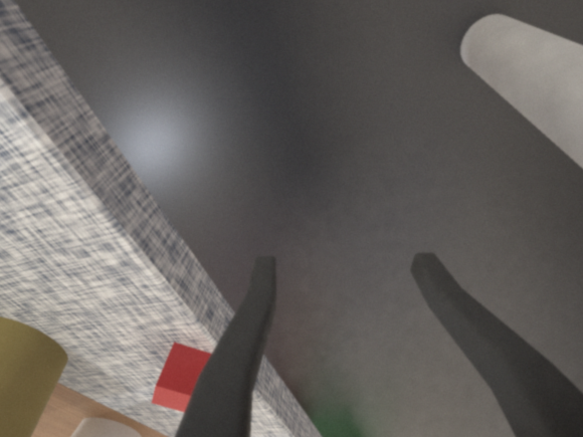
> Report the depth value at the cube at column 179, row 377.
about 17.2 centimeters
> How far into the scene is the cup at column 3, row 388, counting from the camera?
about 16.7 centimeters
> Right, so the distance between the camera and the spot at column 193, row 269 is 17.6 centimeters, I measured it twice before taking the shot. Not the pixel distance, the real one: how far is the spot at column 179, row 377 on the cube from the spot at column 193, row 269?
about 5.7 centimeters
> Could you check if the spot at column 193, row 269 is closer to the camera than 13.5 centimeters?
no
